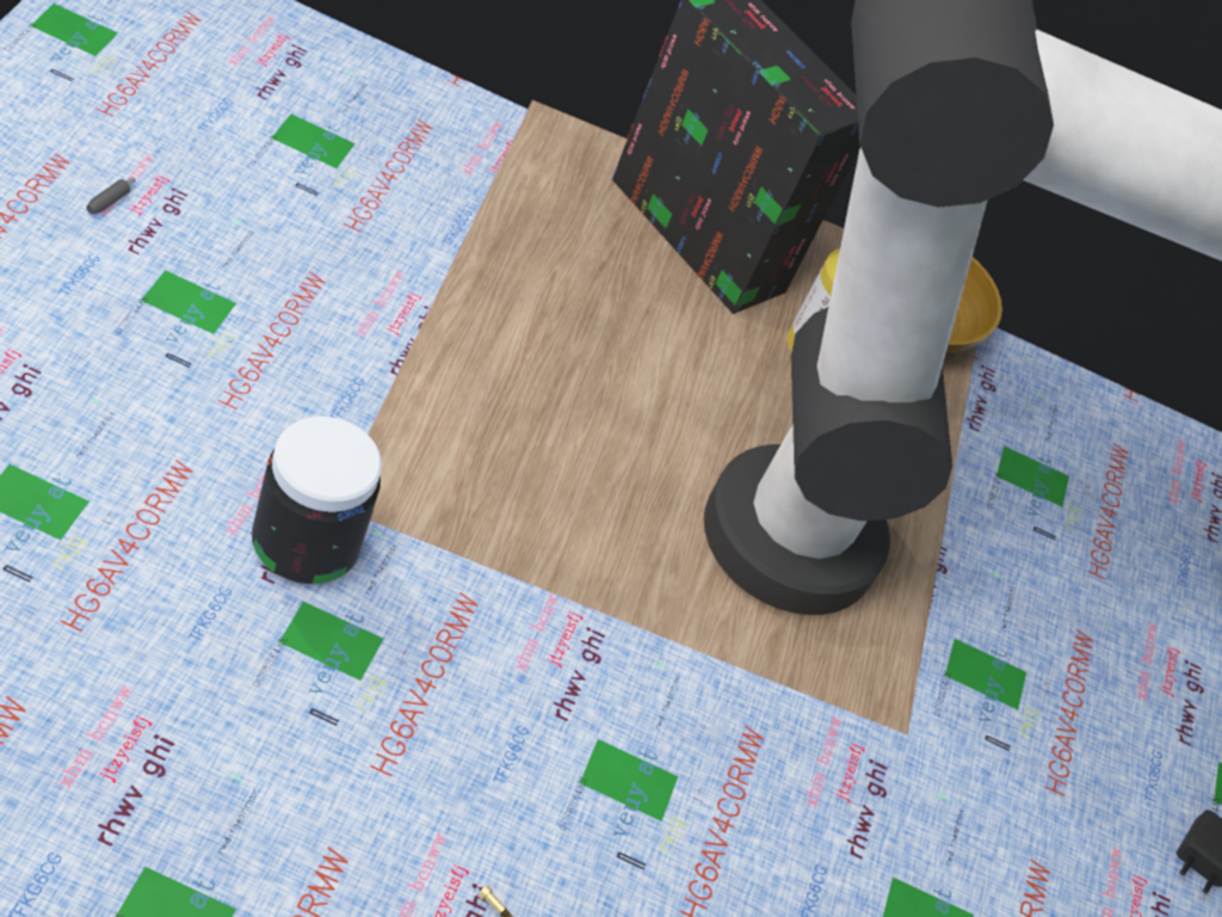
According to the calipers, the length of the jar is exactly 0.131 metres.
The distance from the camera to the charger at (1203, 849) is 1.493 metres.
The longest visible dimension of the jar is 0.131 metres.
